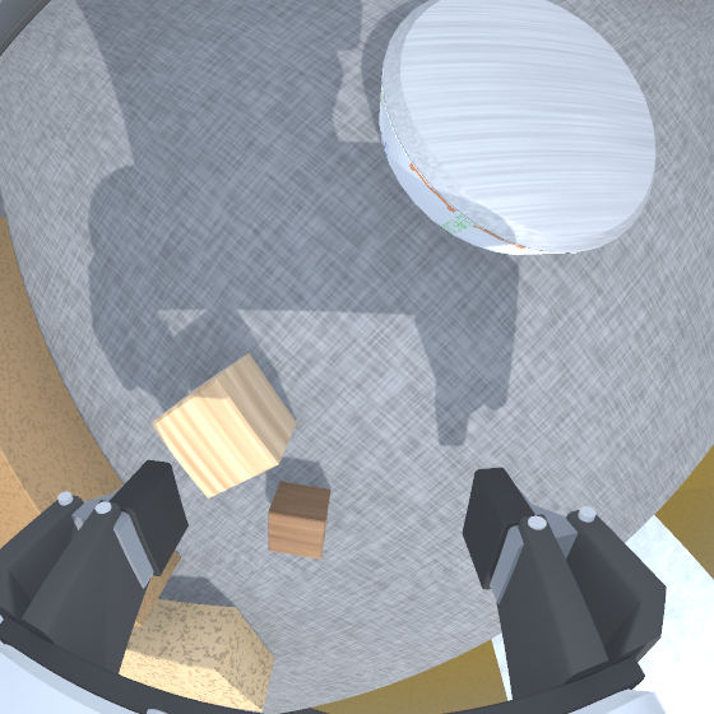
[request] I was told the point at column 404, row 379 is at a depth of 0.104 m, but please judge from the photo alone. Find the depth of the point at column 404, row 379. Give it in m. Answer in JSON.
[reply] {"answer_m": 0.118}
